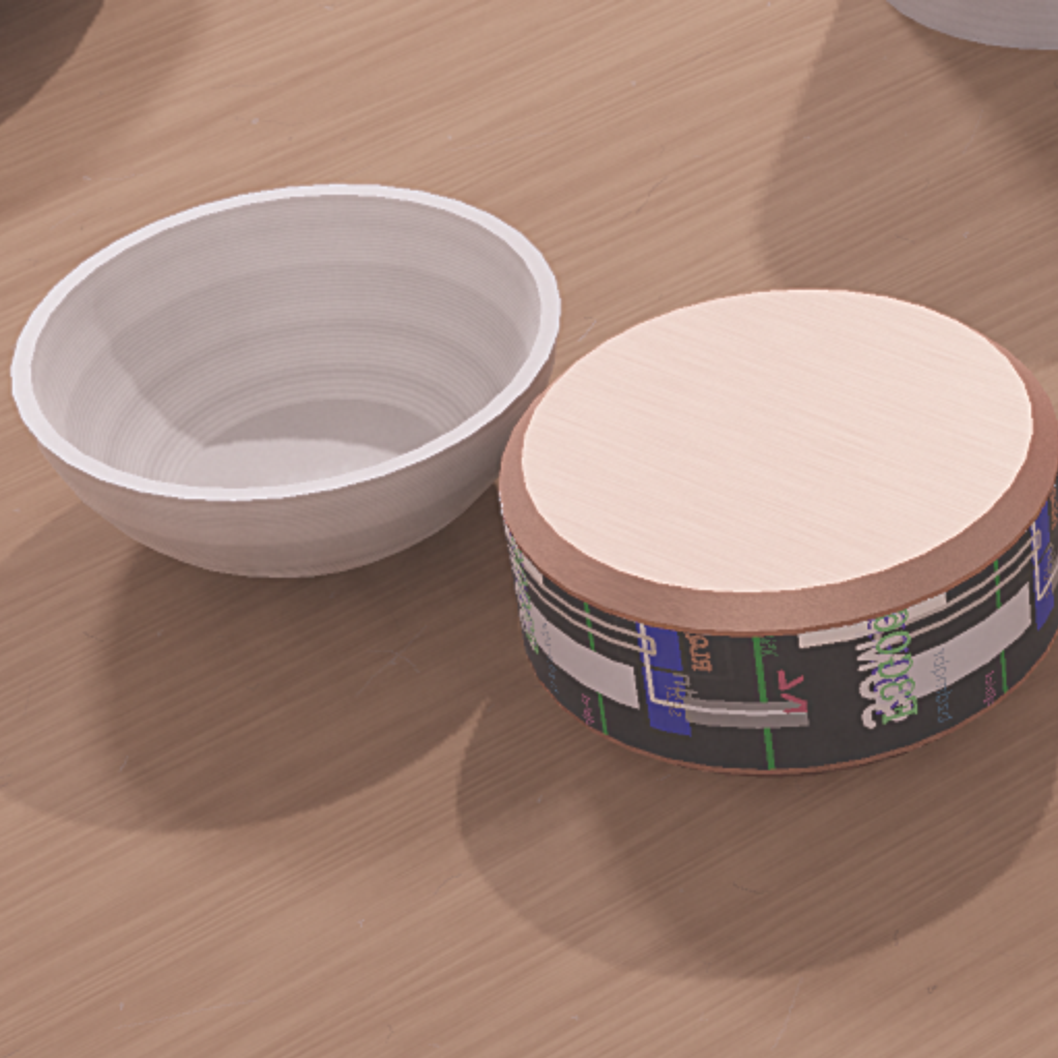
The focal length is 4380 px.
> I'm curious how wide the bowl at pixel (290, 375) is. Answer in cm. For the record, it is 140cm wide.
140cm can't be right. It looks like about 8.5cm.
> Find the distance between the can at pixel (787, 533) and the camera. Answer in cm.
64cm
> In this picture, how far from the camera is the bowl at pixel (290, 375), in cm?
72.9cm
